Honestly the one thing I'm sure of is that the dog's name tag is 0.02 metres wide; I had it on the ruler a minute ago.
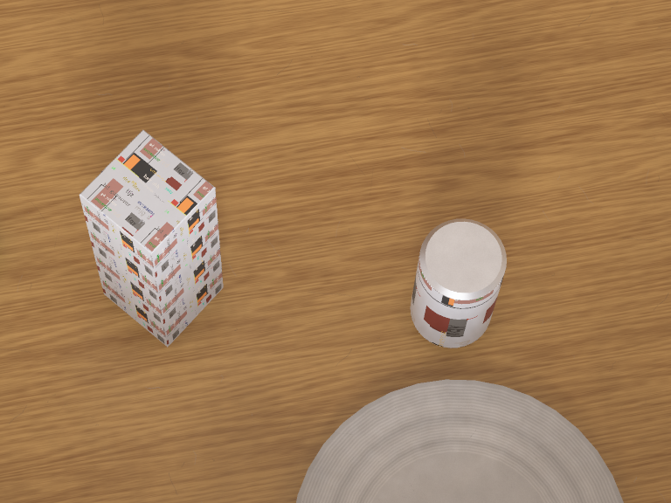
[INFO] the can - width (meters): 0.06
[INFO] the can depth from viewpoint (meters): 1.47
